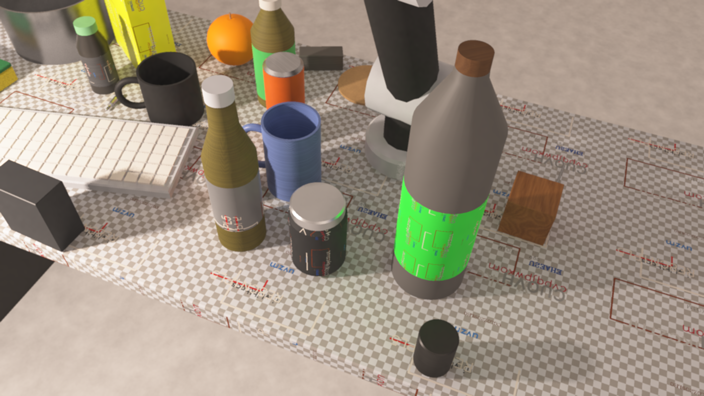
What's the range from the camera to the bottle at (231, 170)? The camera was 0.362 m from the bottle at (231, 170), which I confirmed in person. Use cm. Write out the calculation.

Depth ≈ 36.2 cm (from the question)
So the depth is 36.2 cm.
